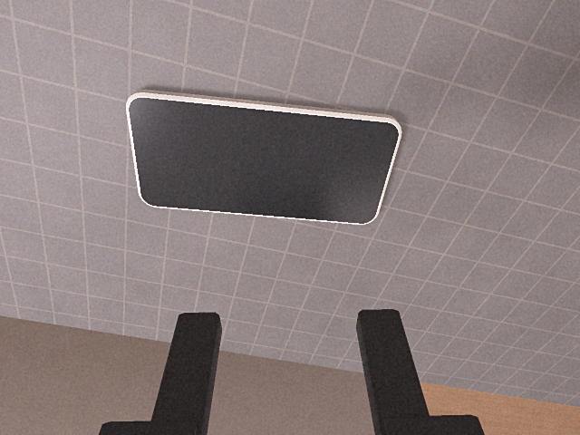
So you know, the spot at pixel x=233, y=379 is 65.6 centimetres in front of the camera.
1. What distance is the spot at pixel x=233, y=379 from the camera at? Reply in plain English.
The camera is 65.6 centimetres from the spot at pixel x=233, y=379.
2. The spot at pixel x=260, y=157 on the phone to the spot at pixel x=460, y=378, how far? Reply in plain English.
It comes to 29.2 centimetres.
